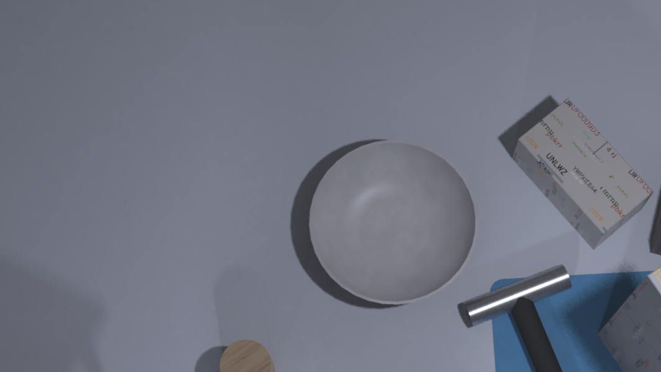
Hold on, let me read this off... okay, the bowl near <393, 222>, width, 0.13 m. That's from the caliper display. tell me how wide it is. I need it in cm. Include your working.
Actual size = 13.0 cm (given)
There's nothing to calculate: the width is 13.0 cm.
